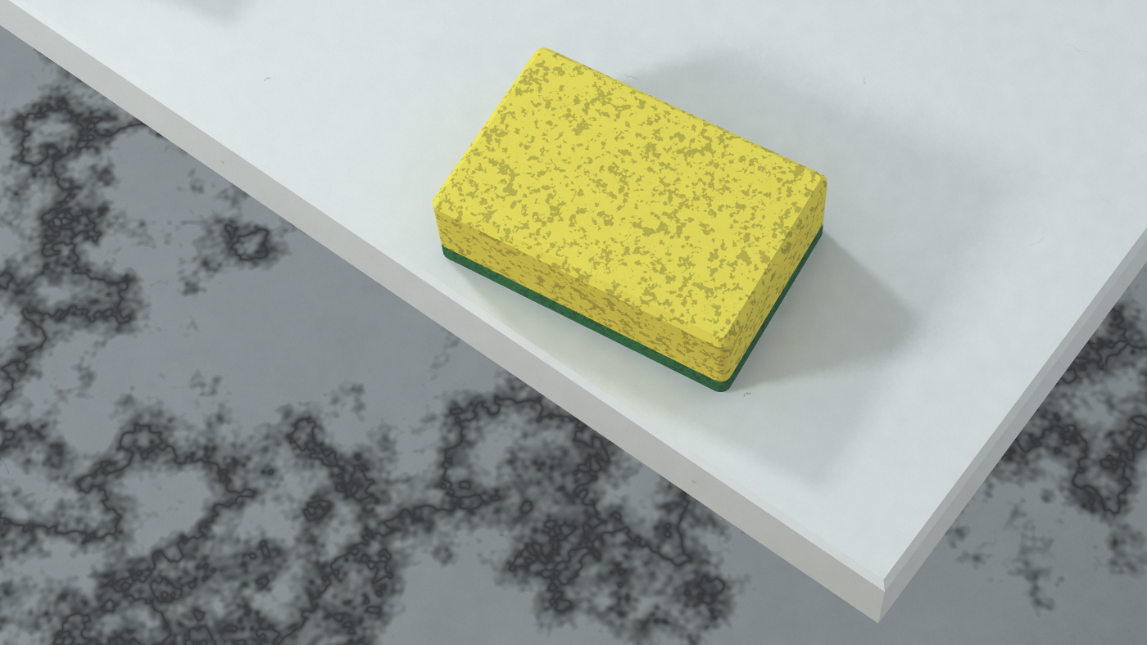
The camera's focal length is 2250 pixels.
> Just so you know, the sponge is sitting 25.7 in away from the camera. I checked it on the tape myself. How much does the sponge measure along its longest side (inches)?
4.1 in
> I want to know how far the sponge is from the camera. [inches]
25.7 in
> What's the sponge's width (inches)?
2.8 in
